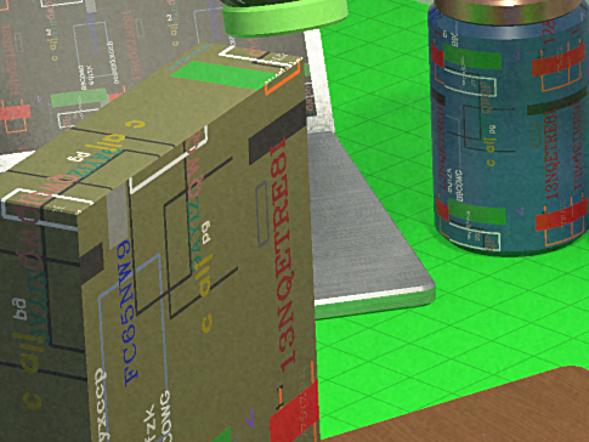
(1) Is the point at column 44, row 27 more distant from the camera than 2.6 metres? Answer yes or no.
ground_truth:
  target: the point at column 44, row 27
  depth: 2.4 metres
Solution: no
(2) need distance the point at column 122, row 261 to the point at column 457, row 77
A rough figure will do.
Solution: 0.5 metres
